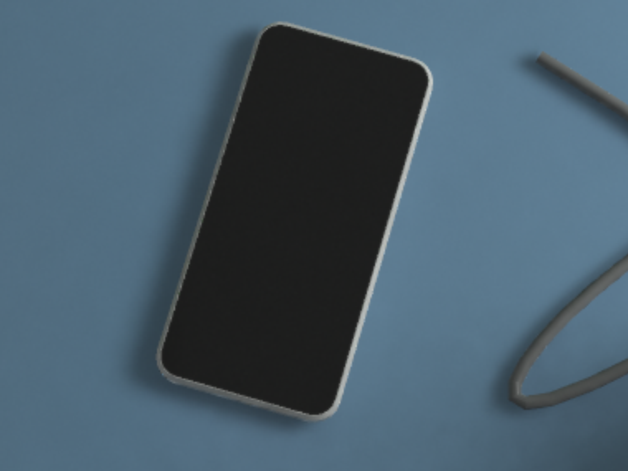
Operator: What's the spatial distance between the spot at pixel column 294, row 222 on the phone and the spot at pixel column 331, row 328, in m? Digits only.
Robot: 0.05
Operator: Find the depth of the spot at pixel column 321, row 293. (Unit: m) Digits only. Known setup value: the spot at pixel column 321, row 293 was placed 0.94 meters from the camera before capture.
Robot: 0.94
